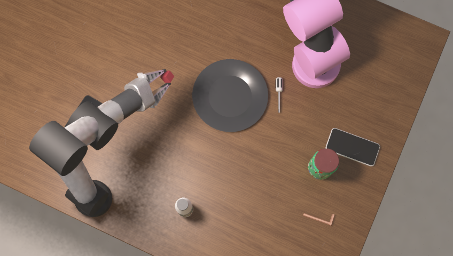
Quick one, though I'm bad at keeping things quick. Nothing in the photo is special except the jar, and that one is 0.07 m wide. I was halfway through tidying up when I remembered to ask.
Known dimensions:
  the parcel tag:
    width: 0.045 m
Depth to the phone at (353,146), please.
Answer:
roughly 1.81 m
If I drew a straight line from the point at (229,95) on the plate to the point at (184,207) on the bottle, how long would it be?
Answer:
roughly 0.39 m
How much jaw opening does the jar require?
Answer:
0.07 m
